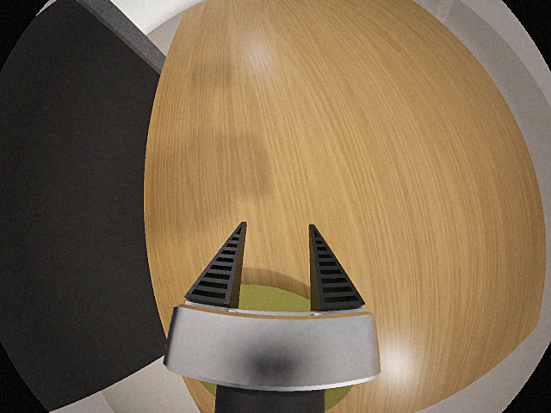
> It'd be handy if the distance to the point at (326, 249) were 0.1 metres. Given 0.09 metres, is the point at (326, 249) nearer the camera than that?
No.
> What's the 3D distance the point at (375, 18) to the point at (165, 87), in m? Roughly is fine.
0.51 metres or so.
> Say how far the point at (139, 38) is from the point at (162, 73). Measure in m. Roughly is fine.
Roughly 0.93 metres.
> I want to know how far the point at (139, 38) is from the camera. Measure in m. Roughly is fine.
Somewhere near 0.62 metres.
